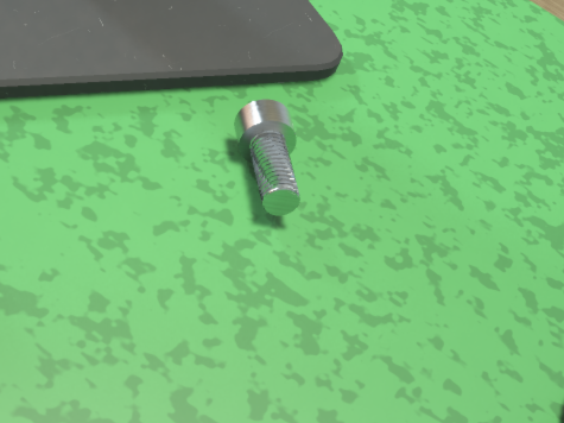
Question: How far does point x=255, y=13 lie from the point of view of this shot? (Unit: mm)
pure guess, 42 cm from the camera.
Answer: 585 millimeters

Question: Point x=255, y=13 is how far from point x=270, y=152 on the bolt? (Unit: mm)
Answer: 117 millimeters

